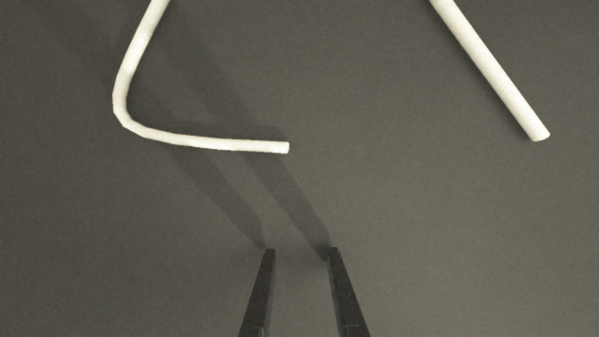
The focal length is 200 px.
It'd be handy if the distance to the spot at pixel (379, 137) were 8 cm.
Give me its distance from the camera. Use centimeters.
10

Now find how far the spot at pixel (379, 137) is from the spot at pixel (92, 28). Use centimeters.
16

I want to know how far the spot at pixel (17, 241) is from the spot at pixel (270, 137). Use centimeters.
20

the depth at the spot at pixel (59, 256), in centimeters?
14

